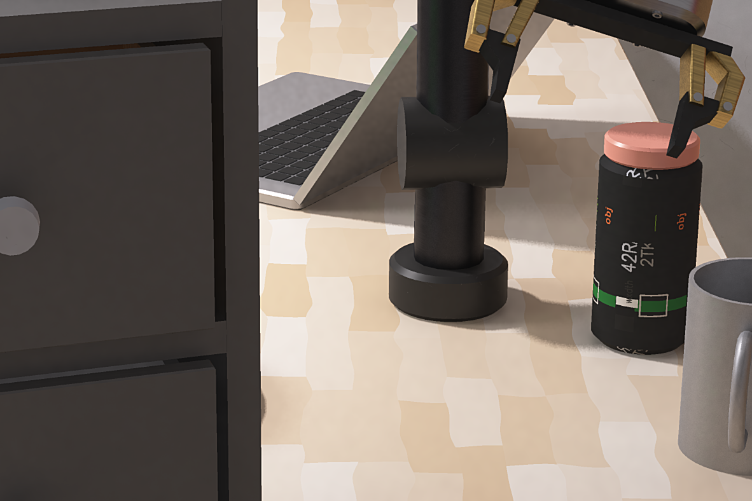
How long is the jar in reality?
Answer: 16 centimetres
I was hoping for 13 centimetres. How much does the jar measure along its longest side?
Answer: 16 centimetres
